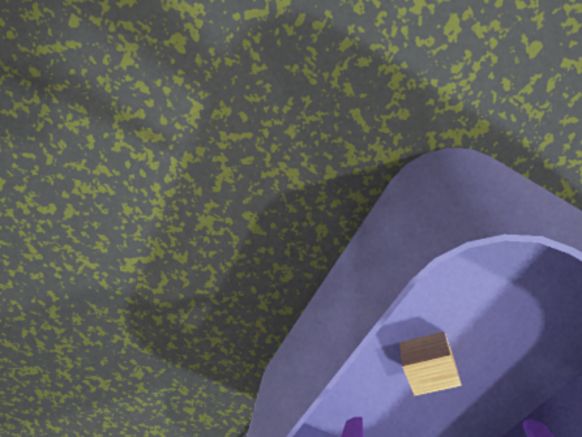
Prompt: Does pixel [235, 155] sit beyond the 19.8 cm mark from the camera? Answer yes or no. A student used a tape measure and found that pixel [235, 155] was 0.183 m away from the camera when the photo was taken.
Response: No

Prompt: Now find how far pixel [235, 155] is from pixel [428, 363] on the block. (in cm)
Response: 13.5

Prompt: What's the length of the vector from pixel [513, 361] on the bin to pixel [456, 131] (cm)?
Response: 13.2

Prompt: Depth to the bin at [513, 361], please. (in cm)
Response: 20.7

